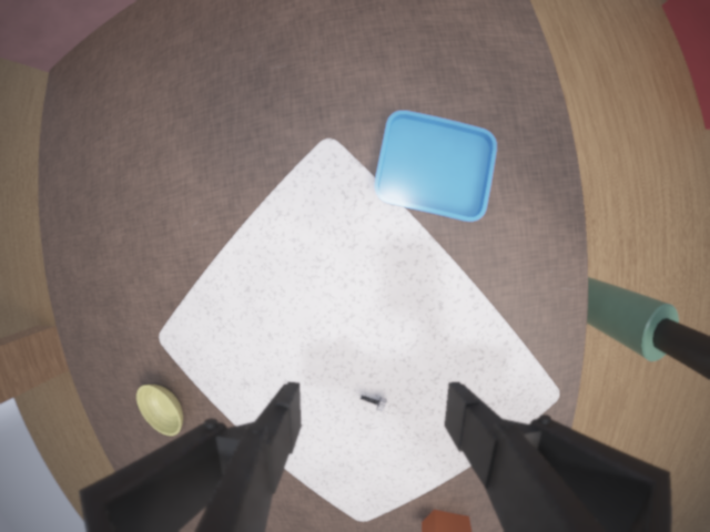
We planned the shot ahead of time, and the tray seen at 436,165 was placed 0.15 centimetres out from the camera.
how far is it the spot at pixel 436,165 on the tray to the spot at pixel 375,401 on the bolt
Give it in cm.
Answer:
29 centimetres
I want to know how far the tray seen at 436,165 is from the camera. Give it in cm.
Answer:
Roughly 32.9 centimetres. The 0.15 centimetres figure must have the wrong number or unit.
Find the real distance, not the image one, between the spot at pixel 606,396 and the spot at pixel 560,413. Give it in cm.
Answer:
128 centimetres
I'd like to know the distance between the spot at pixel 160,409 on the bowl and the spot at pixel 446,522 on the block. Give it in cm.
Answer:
51 centimetres
